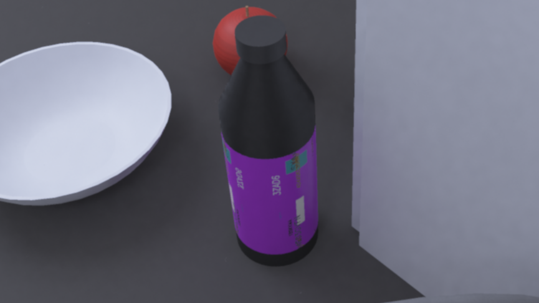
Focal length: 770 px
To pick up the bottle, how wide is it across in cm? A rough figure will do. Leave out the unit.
6
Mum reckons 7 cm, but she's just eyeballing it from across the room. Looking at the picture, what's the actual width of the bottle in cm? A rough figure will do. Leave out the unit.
6
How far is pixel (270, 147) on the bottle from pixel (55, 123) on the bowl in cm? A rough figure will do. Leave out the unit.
28
